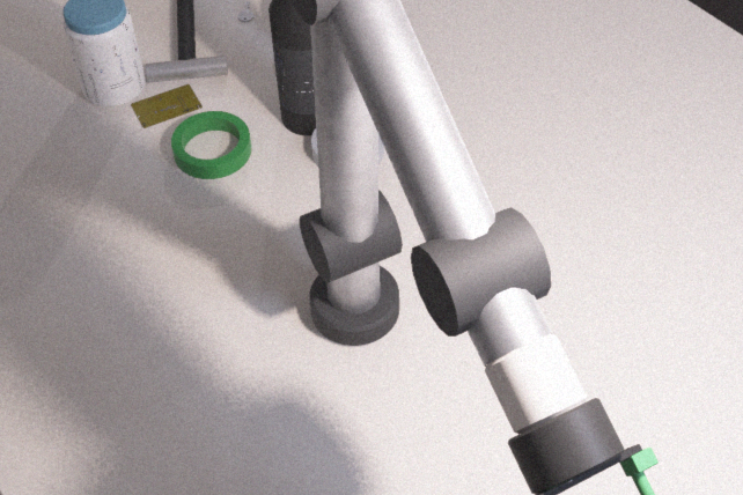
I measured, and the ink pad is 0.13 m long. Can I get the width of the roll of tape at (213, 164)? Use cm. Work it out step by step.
Distance from the camera ≈ 152.6 cm
Edge pixels: (171, 145), (250, 145)
Apparent size = 250 - 171 = 79 px
Focal length ≈ 1180 px
Physical size = distance from the camera · apparent size / focal length = 152.6 · 79 / 1180 = 10.2 cm
